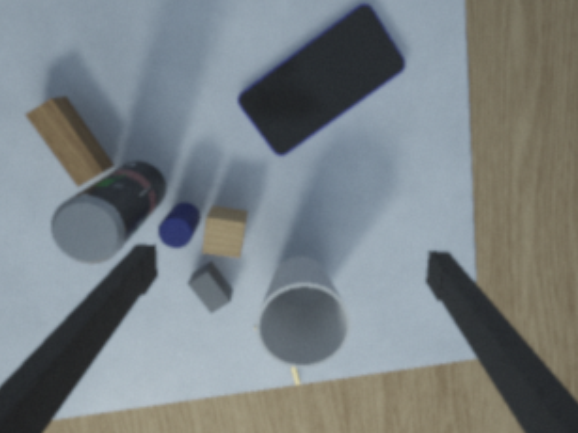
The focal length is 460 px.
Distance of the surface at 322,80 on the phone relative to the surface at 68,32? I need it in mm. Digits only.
238
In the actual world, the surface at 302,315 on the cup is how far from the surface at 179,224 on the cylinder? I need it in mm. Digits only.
163
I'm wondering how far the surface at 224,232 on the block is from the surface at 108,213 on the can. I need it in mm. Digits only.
129
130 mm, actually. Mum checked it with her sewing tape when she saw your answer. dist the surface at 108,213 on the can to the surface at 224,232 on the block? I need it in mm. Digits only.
130
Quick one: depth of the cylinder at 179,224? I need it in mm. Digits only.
430
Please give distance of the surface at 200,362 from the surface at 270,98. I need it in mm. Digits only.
305
